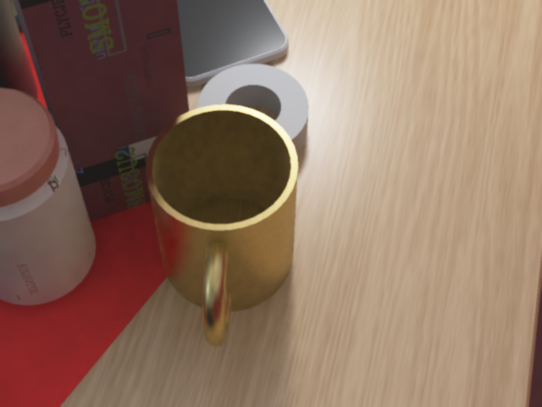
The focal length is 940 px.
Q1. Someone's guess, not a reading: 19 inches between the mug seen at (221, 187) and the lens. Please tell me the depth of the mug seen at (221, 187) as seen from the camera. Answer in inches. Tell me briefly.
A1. The camera sees the mug seen at (221, 187) at a depth of 20.1 inches.

